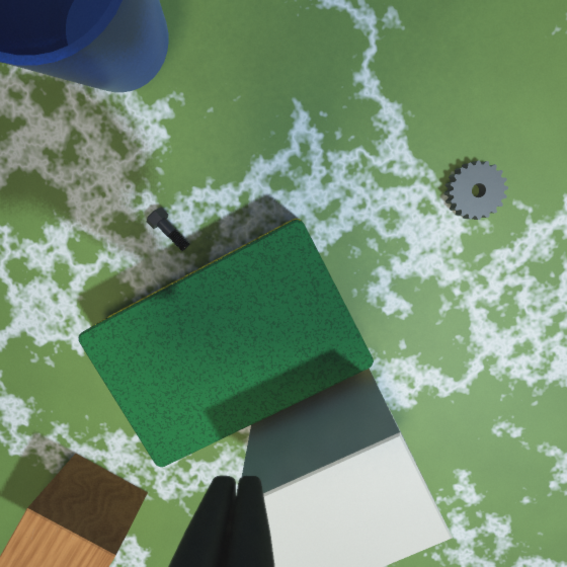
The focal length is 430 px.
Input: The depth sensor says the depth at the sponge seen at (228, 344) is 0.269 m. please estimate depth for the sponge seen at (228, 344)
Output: 0.269 m.
